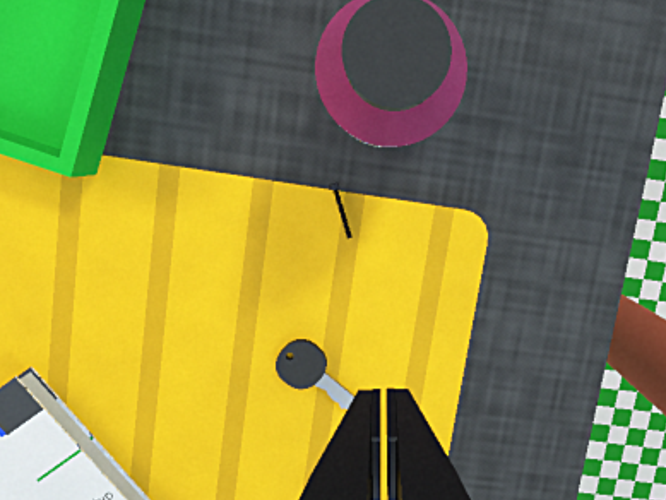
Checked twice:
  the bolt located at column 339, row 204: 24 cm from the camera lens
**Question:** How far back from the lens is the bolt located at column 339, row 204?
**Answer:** The stated value is 24 cm.

